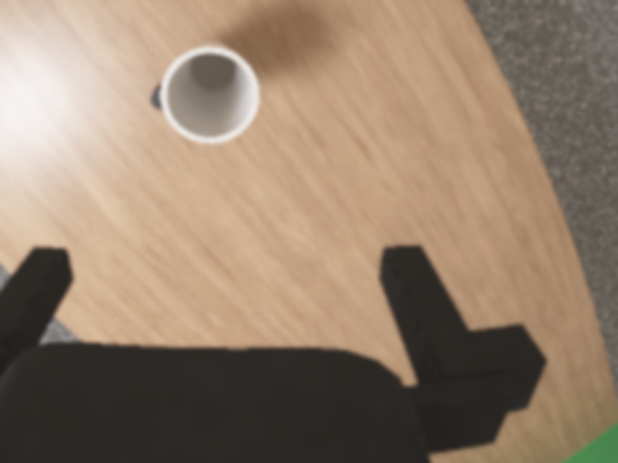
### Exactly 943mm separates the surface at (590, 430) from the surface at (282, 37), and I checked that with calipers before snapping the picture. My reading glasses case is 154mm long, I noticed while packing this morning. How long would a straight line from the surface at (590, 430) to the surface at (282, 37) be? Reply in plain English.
I get 943mm.

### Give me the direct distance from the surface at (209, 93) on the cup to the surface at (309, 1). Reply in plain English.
It comes to 120mm.

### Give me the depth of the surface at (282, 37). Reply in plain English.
It's 409mm away.

